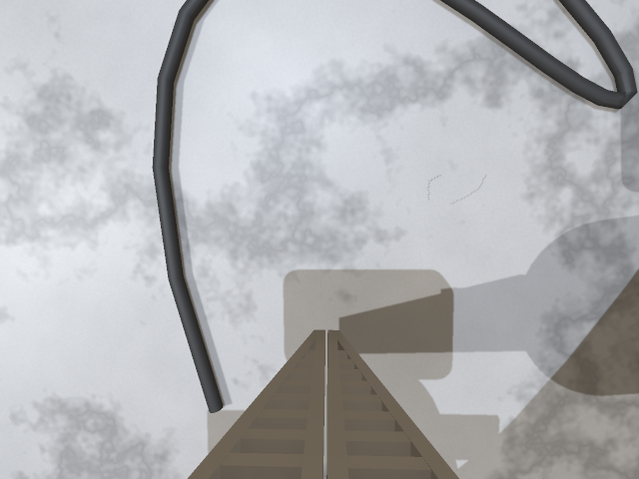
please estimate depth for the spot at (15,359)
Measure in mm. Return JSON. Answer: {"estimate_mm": 152}
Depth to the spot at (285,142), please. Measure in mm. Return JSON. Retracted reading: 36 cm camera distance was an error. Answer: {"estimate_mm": 143}
